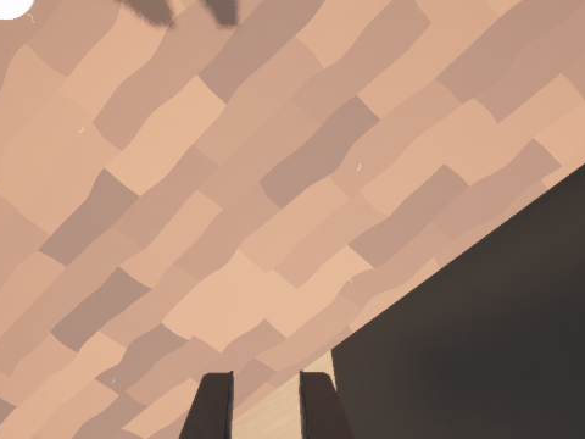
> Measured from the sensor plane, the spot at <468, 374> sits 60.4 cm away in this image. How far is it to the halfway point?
30.2 cm
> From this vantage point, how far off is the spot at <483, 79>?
Approx. 22.1 cm
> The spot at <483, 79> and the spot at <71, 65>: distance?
Approx. 15.4 cm
